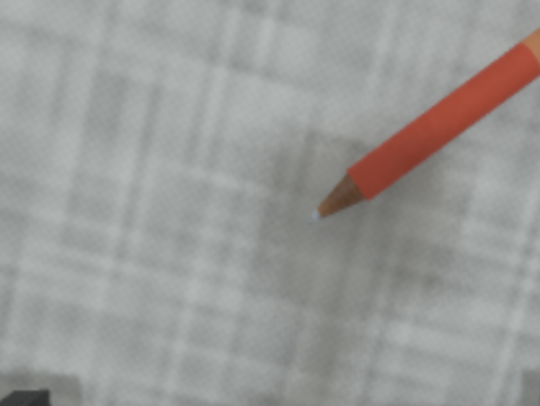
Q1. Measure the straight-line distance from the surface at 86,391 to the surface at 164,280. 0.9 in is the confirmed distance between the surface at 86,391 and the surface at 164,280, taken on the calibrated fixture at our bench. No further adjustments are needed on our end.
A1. 0.9 in

